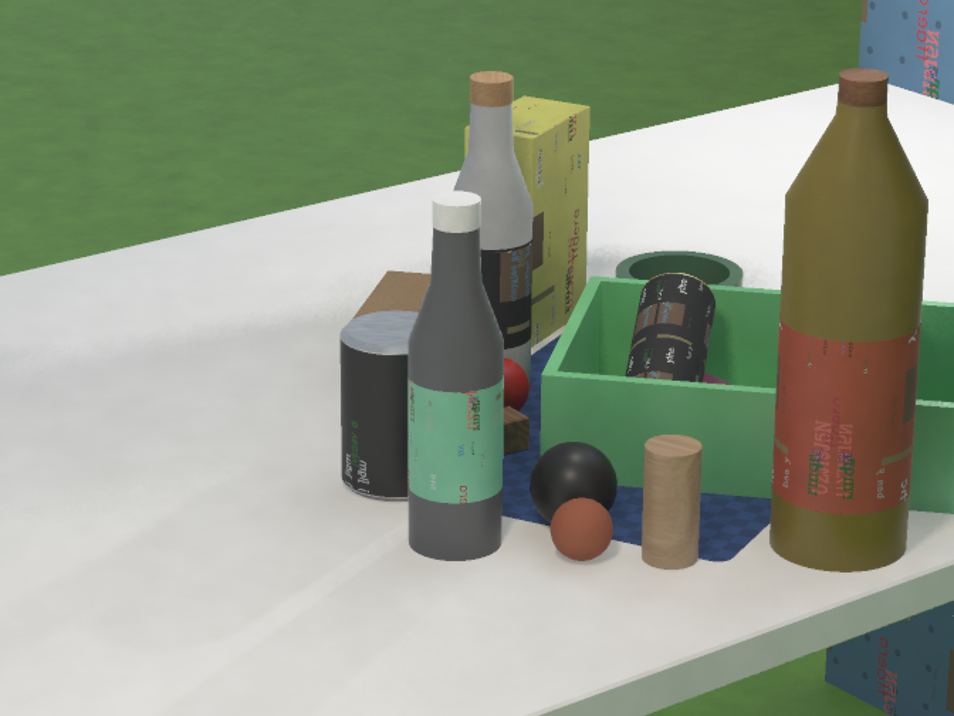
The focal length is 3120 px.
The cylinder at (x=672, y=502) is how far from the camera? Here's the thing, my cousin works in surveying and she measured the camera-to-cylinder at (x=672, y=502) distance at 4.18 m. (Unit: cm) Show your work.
Distance from the camera: about 418.0 cm, as given
Answer: 418.0 cm
